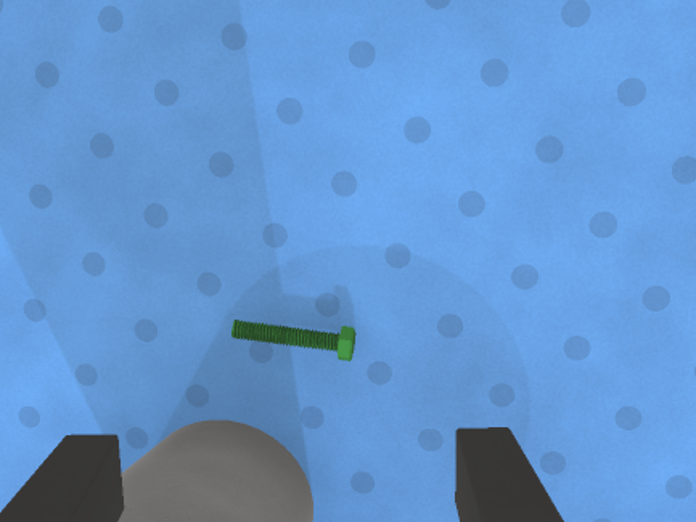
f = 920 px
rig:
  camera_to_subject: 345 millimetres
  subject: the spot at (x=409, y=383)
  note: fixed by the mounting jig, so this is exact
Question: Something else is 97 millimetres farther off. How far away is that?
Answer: 442 millimetres

